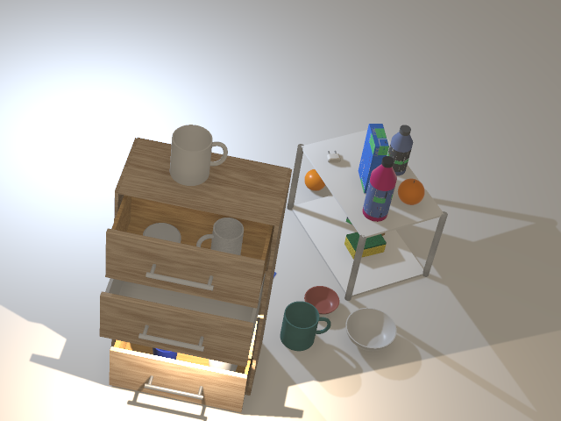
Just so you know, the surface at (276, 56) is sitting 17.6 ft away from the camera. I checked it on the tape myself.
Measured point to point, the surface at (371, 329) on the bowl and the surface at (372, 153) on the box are 2.2 ft apart.
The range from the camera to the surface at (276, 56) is 17.6 ft.
